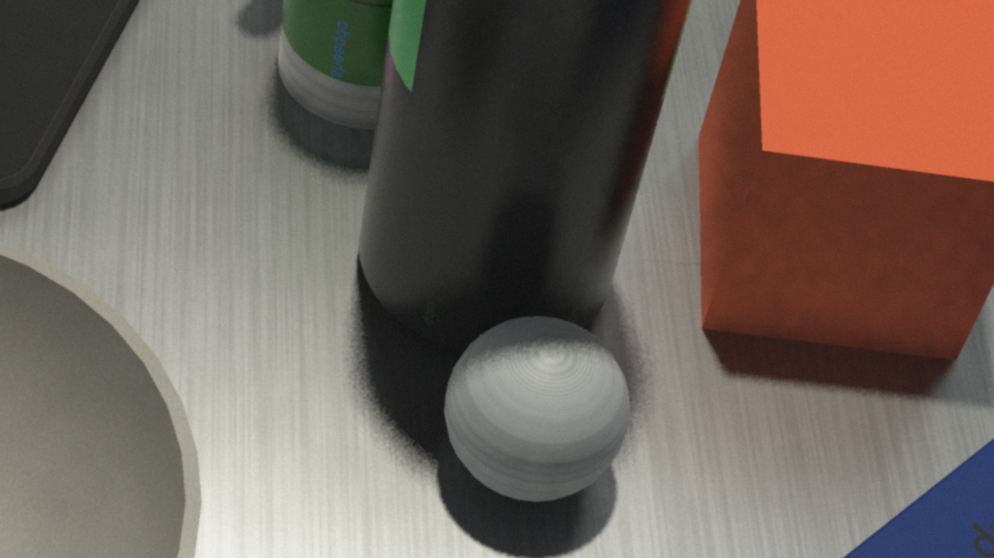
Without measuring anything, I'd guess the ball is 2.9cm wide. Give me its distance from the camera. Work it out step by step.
True size ≈ 3.9 cm
Edge pixels: (471, 473), (602, 342)
Size in the image = √((602 − 471)² + (473 − 342)²) = 185 px
Focal length ≈ 2260 px
Depth = focal length × true size ÷ size in the image = 2260 × 3.9 ÷ 185 = 47.6 cm
